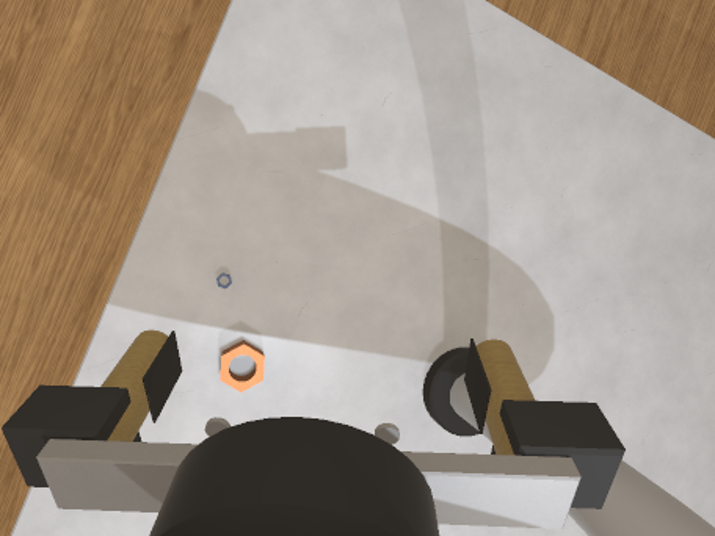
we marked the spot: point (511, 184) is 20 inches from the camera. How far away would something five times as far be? 100 inches
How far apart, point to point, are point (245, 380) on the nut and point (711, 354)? 22.1 inches
